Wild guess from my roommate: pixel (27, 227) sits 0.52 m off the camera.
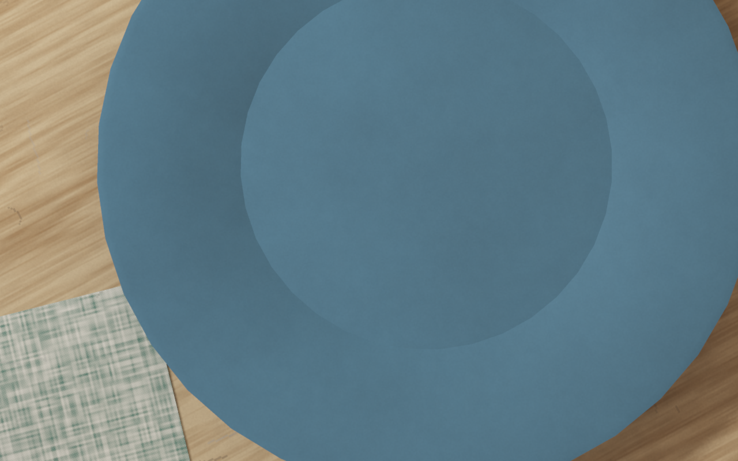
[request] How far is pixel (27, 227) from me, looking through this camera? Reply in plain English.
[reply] Maybe 0.564 m.
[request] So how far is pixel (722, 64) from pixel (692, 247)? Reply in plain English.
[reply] Around 0.067 m, point to point.
